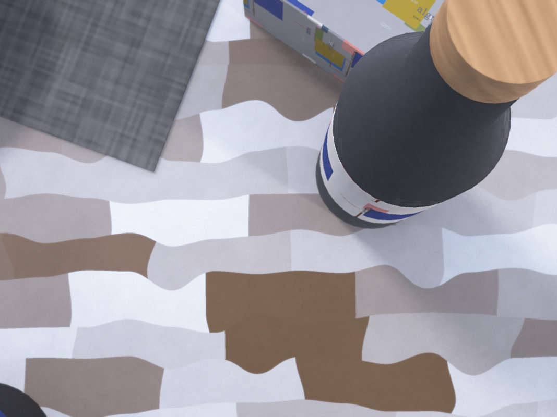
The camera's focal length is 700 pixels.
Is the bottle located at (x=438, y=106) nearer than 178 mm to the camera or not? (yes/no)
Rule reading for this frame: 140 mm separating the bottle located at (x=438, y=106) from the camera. Yes
